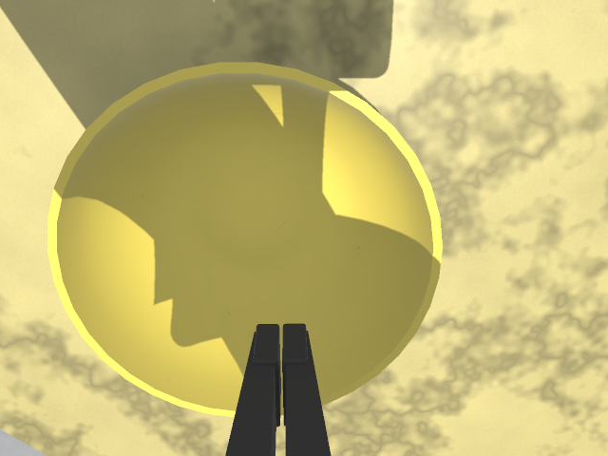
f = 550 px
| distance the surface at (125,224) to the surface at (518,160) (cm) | 15.8 |
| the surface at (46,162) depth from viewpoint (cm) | 21.8 |
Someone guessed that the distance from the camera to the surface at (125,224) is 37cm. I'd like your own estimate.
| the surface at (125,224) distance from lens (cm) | 20.9 |
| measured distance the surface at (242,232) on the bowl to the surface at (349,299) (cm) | 5.2 |
